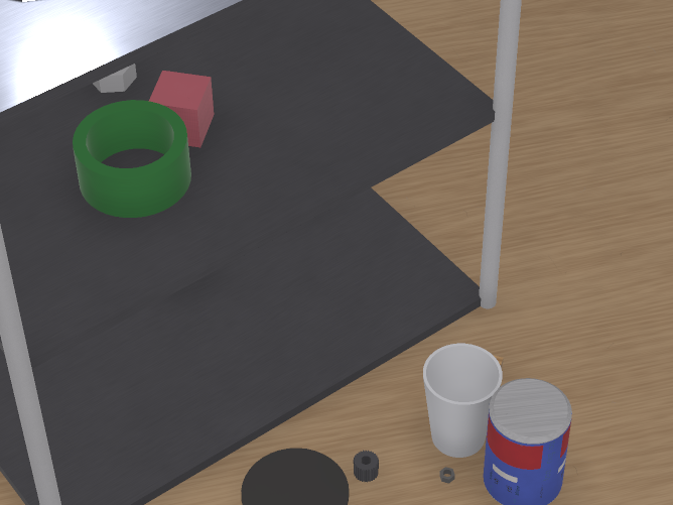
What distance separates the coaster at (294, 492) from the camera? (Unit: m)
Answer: 1.6 meters
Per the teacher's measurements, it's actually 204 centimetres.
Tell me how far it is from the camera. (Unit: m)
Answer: 2.04 meters
